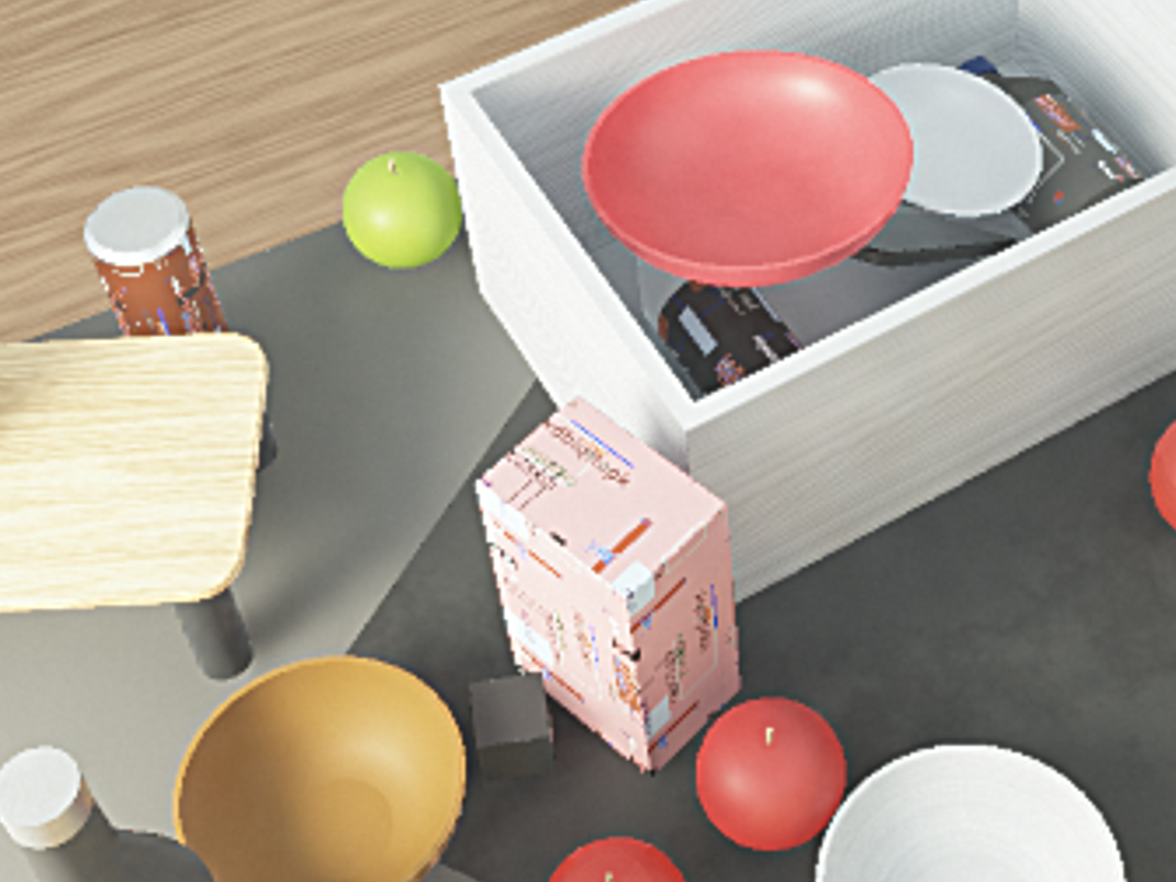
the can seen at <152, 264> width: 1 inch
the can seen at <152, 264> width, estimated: 1 inch
